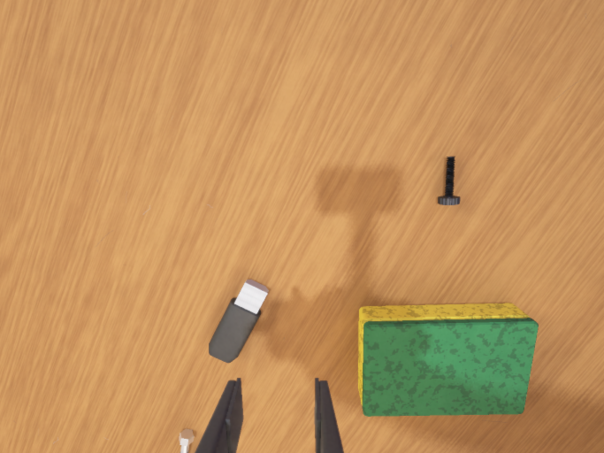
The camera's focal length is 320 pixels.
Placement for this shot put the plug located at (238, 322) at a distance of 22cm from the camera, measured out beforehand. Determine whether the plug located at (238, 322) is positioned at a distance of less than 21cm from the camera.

Nope

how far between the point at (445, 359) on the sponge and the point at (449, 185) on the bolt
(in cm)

I get 11cm.

